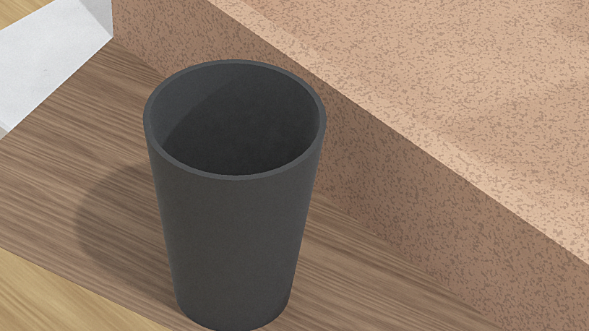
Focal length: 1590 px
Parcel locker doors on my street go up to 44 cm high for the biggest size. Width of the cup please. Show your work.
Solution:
Distance from the camera ≈ 72.3 cm
Opposite edges: (159, 209), (315, 180)
Span in pixels = √((315 - 159)² + (209 - 180)²) = 159 px
Physical span = distance from the camera × span in pixels / focal length = 72.3 × 159 / 1590 = 7.2 cm
